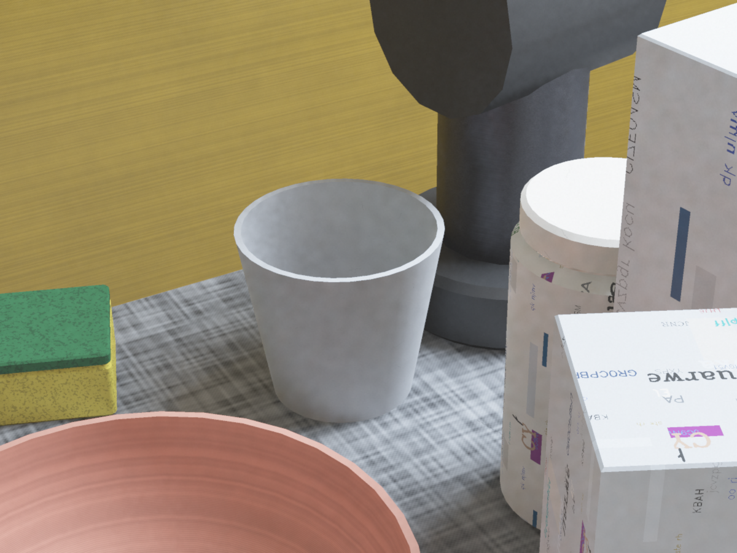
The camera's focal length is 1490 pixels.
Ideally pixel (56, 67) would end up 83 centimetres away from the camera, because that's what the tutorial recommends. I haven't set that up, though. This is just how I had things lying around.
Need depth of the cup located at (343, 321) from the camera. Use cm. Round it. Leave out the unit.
63
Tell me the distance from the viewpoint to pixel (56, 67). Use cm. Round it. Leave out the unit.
92
